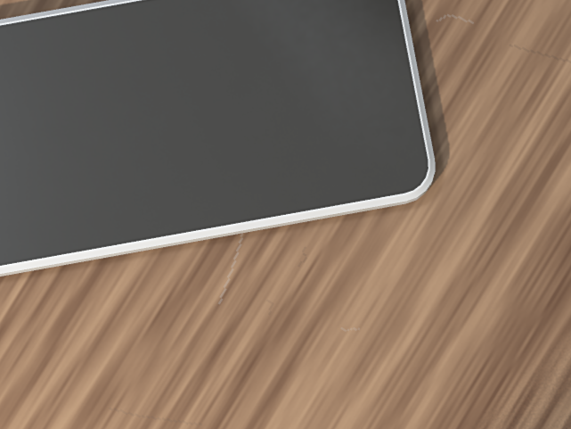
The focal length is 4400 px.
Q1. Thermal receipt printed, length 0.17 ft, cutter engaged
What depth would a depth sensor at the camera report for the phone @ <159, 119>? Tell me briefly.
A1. The range from the camera to the phone @ <159, 119> is 4.1 ft.

